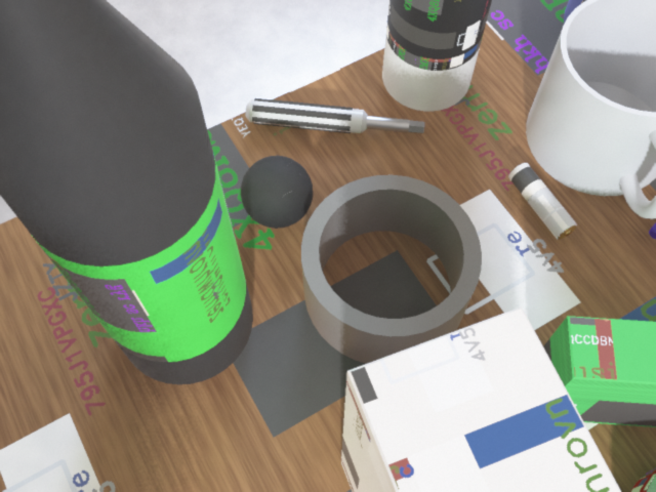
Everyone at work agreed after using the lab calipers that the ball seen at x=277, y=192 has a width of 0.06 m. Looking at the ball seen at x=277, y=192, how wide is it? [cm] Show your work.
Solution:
Actual size ≈ 6.0 cm (from the question)
There's nothing to calculate: the width is 6.0 cm.
